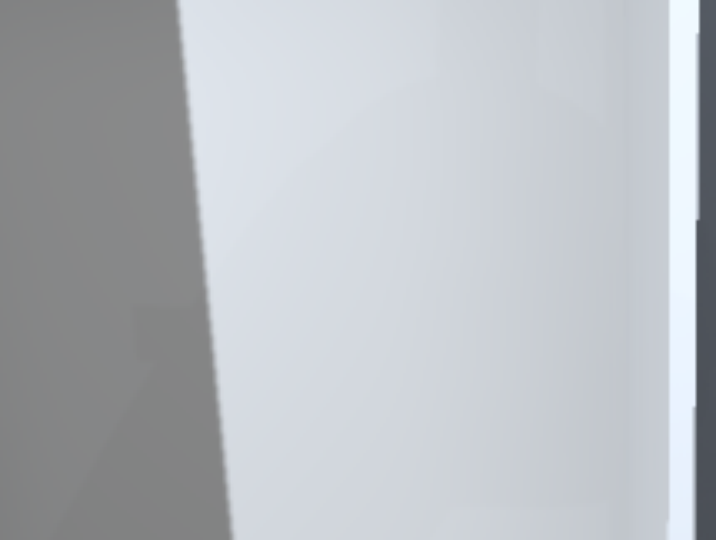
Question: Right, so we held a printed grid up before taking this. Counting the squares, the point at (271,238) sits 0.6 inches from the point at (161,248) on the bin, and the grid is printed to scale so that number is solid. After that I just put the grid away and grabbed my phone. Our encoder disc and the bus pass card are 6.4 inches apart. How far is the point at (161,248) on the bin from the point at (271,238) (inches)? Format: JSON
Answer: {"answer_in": 0.6}

